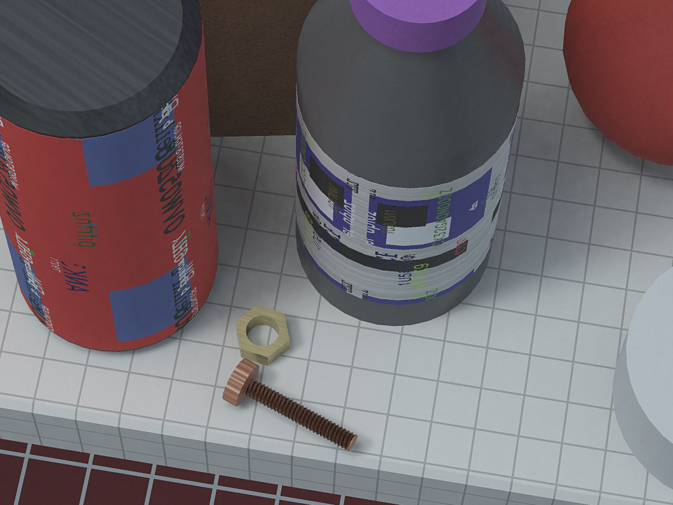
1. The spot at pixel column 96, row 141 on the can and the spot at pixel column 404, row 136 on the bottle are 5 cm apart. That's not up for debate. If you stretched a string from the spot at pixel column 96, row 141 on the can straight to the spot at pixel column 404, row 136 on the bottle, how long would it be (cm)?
I get 5 cm.
